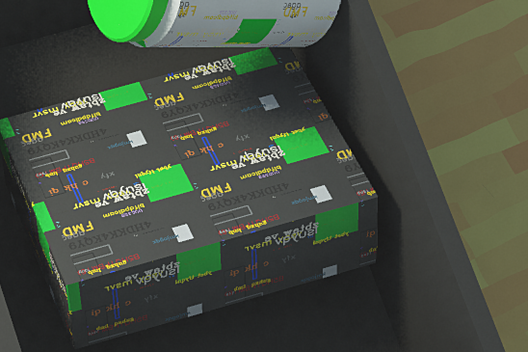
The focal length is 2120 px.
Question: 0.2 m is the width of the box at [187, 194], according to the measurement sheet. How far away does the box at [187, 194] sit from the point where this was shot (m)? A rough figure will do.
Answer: about 1.3 m

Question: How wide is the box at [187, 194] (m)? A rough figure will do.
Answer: 0.2 m

